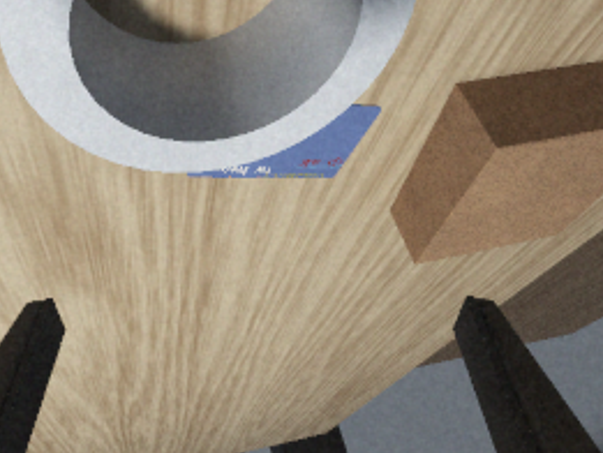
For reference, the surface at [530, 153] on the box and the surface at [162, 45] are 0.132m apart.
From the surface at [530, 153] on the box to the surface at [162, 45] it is 0.132m.
